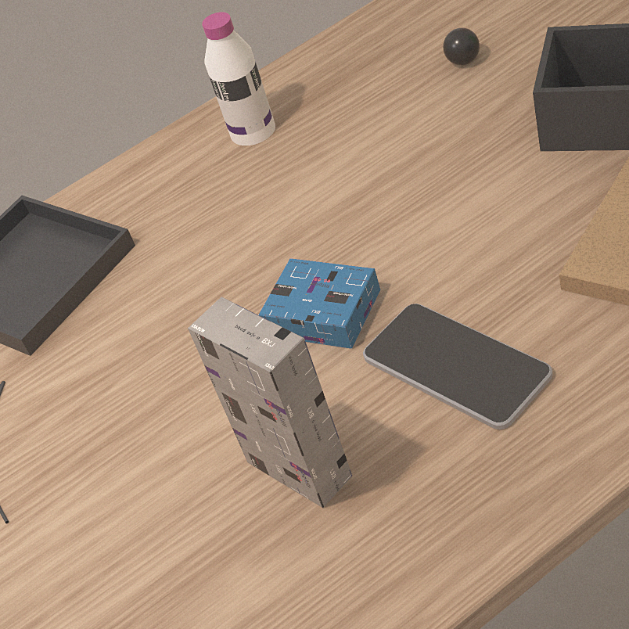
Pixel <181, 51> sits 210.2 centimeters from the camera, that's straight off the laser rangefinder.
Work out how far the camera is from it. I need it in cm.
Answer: 210.2 centimeters
